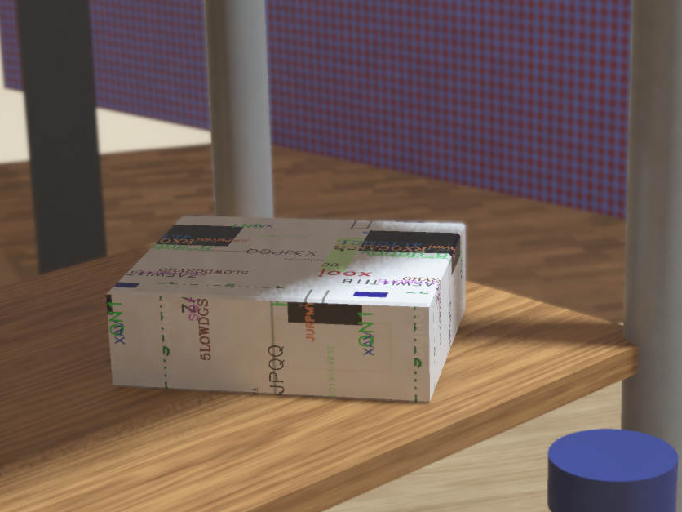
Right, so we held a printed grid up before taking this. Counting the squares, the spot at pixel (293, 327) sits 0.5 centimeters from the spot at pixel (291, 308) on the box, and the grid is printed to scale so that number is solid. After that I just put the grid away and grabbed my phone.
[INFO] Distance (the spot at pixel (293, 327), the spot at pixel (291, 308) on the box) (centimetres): 0.5
